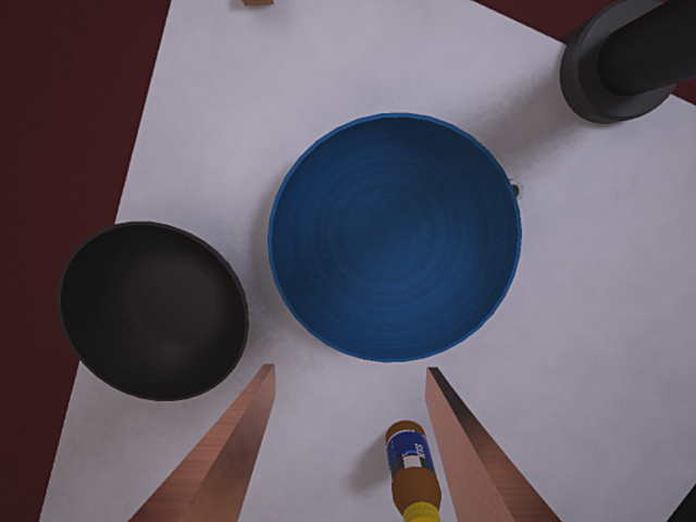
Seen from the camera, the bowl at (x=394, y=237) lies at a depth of 32.7 centimeters.
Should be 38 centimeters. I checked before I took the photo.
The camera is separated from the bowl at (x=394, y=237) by 38 centimeters.
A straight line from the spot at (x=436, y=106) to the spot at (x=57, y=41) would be 144 centimeters long.
